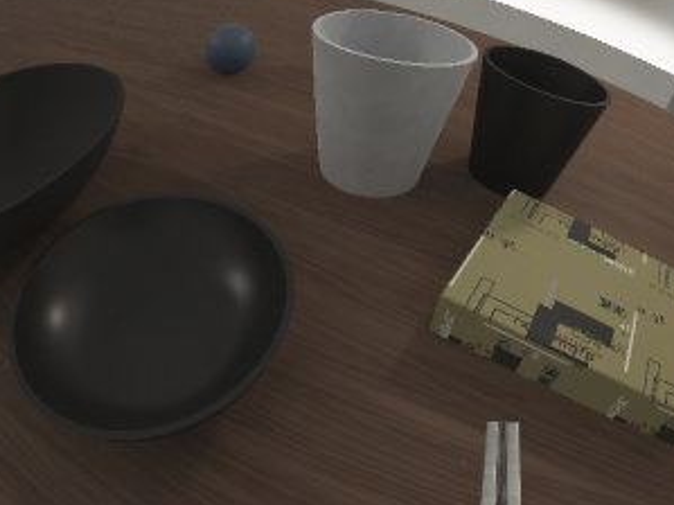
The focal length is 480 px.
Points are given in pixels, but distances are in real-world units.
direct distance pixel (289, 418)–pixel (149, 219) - 11.2 centimeters
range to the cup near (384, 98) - 22.5 centimeters
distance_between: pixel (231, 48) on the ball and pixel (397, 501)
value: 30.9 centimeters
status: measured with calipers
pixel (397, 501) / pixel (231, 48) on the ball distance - 30.9 centimeters
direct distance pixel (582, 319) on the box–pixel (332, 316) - 10.2 centimeters
